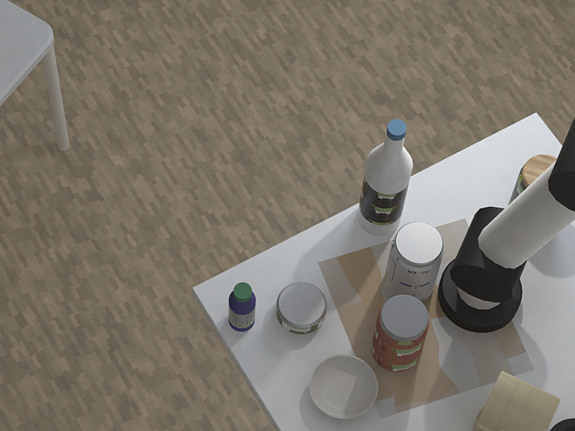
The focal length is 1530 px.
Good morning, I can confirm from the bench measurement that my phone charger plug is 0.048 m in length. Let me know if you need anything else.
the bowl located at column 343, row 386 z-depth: 2.53 m
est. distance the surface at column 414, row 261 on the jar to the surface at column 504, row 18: 1.53 m
